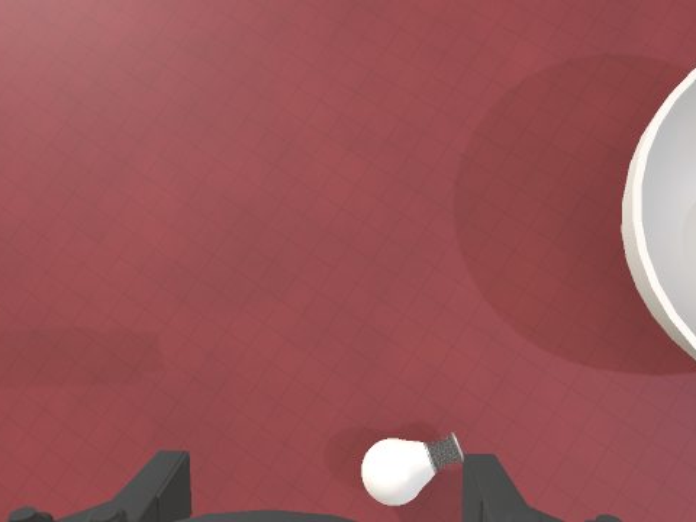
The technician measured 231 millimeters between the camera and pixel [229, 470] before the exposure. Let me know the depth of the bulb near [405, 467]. 204 millimeters
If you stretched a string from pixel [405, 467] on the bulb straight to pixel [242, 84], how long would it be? 169 millimeters
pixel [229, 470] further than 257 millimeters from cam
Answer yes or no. No
